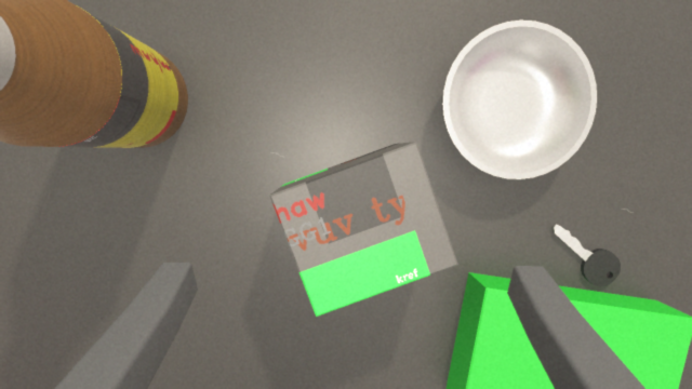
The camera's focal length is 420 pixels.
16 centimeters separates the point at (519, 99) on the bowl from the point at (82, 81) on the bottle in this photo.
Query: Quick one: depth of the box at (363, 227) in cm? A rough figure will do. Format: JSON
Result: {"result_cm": 14}
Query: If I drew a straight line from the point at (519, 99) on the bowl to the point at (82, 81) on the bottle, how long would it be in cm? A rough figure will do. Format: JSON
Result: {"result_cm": 16}
